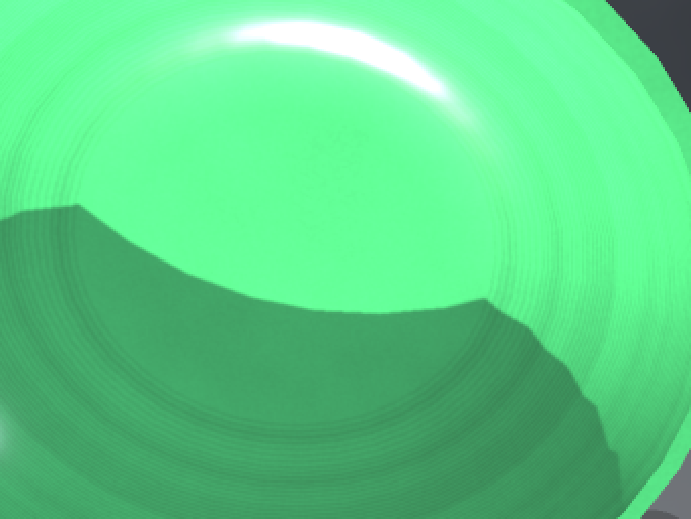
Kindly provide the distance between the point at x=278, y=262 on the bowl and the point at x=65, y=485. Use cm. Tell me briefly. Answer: Around 5.5 cm, point to point.
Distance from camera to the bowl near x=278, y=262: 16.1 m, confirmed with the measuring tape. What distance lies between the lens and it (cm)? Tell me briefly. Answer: I think there's been a mix-up: it looks like 16.1 cm, not 16.1 m.
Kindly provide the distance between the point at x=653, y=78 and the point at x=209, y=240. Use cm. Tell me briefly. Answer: Around 7.7 cm.
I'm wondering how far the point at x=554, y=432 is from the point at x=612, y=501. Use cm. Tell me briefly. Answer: That's roughly 1.6 cm.
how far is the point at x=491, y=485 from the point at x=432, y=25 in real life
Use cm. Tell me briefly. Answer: Roughly 8 cm in a straight line.
